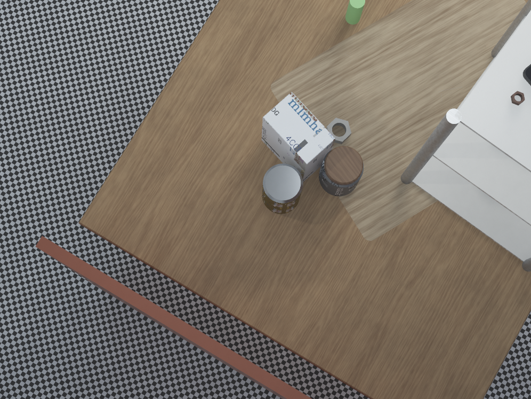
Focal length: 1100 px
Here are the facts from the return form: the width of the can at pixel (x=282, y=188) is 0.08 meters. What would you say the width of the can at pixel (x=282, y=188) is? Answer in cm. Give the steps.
Actual span = 8.0 cm (your figure)
Answer: 8.0 cm
